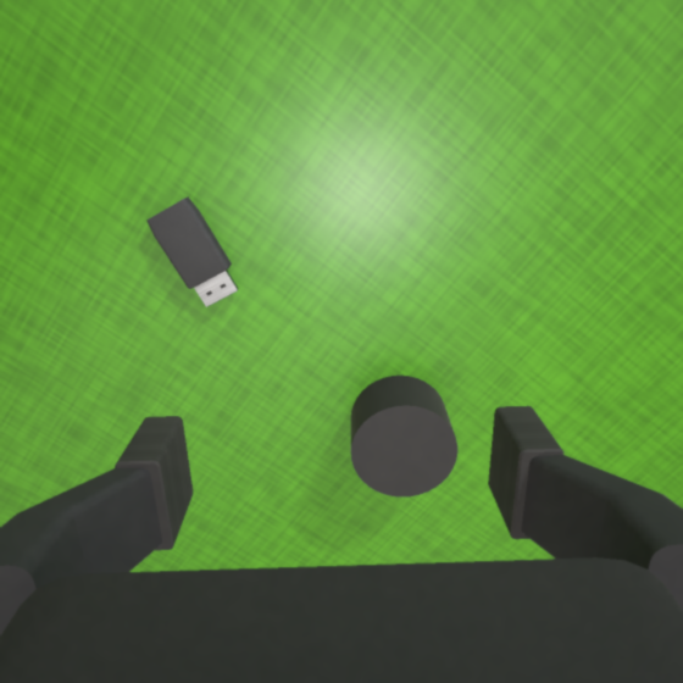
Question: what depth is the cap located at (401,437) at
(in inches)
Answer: 8.1 in

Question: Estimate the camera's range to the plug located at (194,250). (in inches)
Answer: 7.9 in

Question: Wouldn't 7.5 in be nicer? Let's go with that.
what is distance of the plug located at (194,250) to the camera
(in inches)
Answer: 7.9 in

